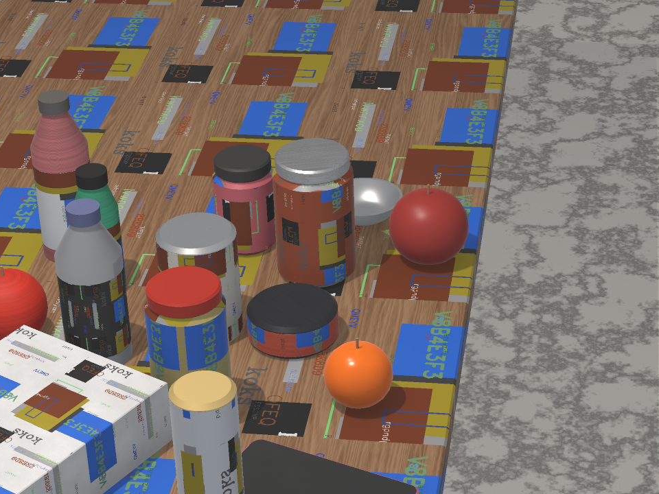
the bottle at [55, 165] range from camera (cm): 181
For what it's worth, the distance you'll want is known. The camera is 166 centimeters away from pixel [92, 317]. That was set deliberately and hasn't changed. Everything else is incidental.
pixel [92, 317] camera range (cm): 166
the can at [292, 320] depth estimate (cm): 169
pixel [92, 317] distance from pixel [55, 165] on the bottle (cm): 21
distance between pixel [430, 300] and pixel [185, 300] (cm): 32
